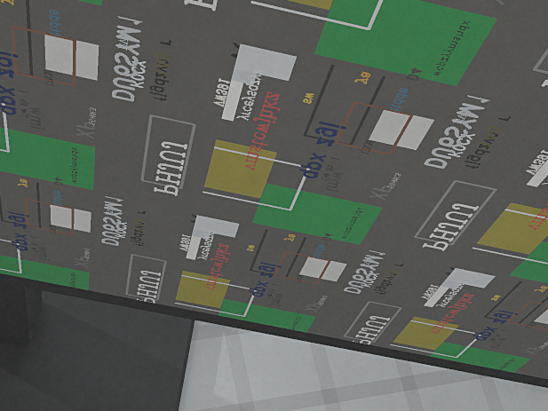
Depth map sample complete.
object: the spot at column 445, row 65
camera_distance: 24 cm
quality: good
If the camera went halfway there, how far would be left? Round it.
12 cm
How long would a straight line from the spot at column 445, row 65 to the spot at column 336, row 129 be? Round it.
4 cm
